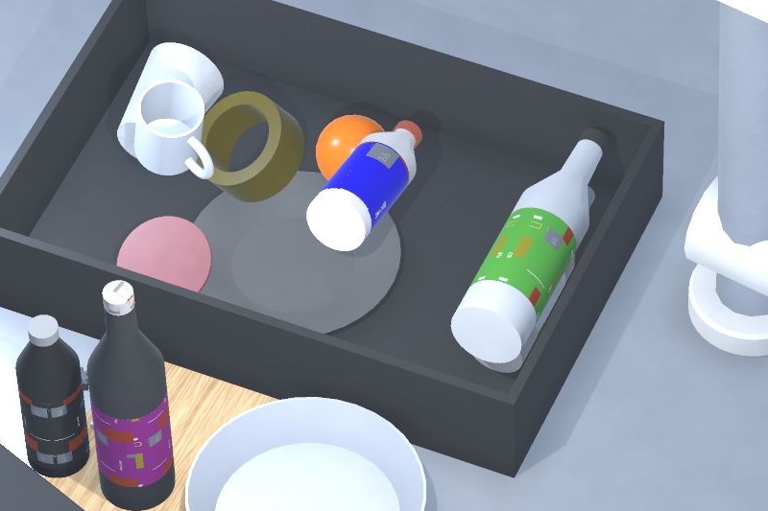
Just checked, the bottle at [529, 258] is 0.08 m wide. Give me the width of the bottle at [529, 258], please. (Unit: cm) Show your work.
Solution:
Actual size ≈ 8.0 cm (given)
Answer: 8.0 cm
